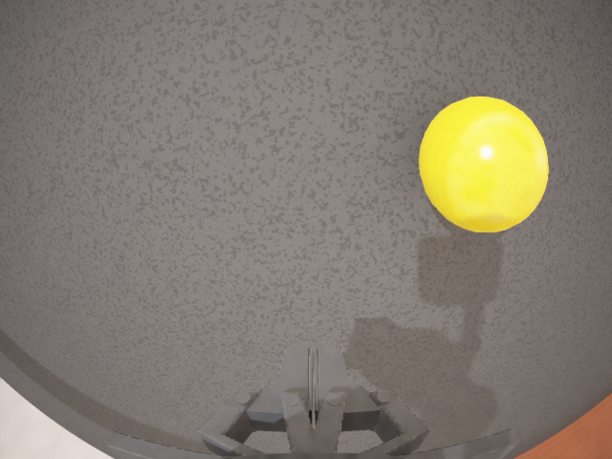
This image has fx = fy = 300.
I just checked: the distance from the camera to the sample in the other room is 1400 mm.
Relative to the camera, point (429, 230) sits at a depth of 154 mm.
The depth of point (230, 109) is 125 mm.
